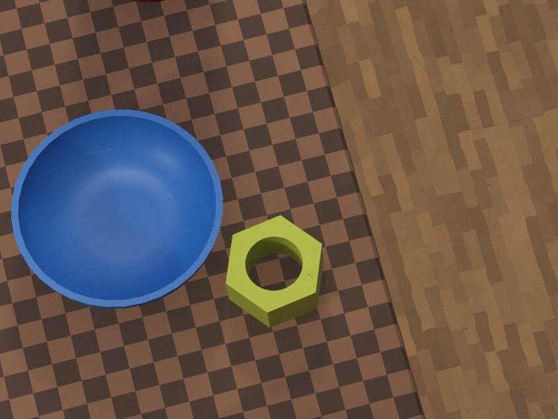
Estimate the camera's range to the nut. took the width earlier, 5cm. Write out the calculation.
Physical size = 5.0 cm (given)
Endpoints: (228, 265), (320, 277)
Apparent size = sqrt((320 - 228)^2 + (277 - 265)^2) = 93 px
Focal length ≈ 2520 px
Depth = focal length * physical size / apparent size = 2520 * 5.0 / 93 = 135.5 cm
